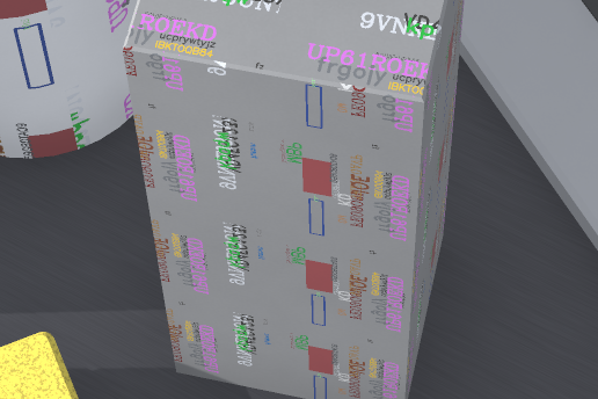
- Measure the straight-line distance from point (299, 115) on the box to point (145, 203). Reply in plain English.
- It comes to 19.3 centimeters.
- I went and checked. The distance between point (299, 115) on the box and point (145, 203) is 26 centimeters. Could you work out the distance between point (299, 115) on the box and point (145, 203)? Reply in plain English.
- 26 centimeters
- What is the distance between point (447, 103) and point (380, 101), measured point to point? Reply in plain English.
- Straight line: 11.9 centimeters.
